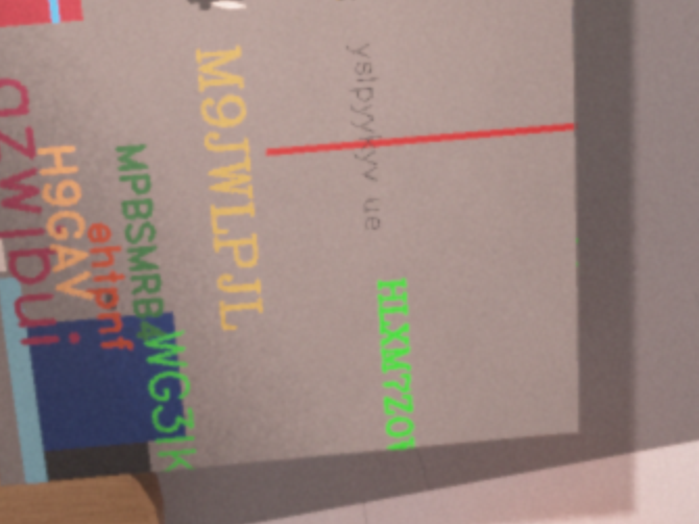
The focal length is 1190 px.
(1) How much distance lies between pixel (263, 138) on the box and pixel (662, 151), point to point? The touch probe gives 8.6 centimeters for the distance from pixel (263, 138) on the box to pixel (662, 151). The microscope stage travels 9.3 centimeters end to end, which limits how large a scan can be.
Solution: 8.6 centimeters.
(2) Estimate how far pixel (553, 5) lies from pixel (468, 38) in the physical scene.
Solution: Approximately 1.5 centimeters.
